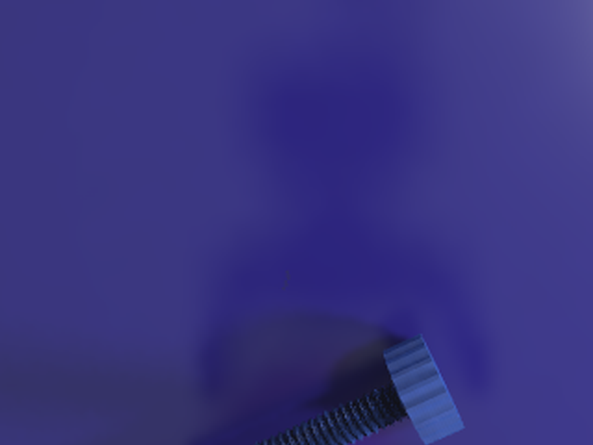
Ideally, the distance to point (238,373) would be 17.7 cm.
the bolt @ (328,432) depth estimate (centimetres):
12.5
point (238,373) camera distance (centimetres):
13.7
